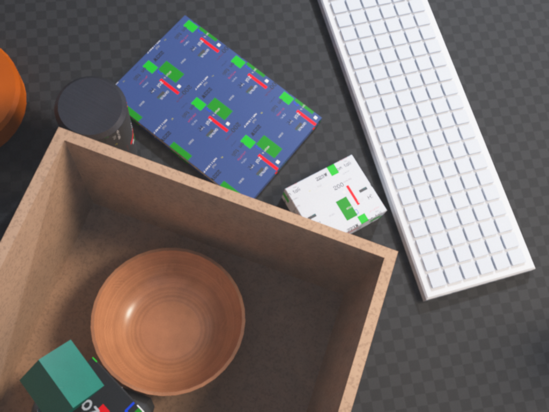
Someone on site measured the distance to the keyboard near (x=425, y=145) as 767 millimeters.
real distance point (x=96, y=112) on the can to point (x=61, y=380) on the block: 242 millimeters
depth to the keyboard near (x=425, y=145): 767 millimeters
